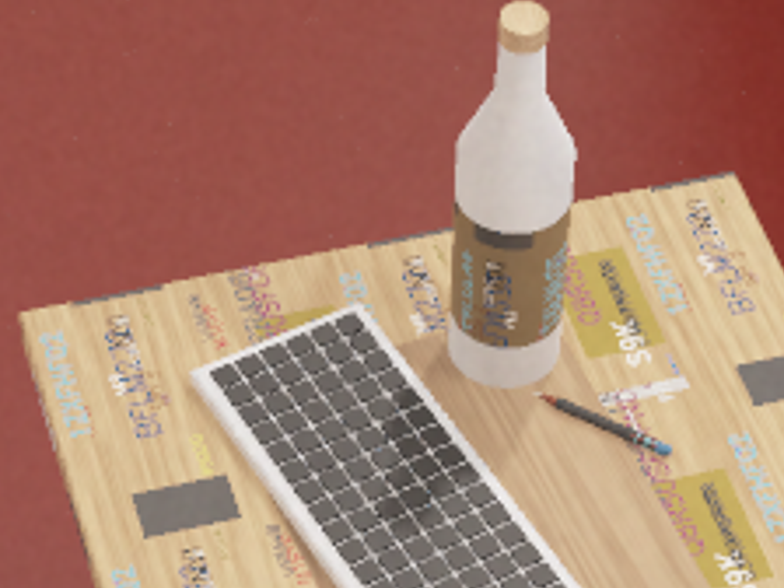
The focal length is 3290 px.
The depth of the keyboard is 2.13 m.
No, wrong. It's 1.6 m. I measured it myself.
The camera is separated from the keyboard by 1.6 m.
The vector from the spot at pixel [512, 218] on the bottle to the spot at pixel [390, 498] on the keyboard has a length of 0.15 m.
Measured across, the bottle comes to 0.05 m.
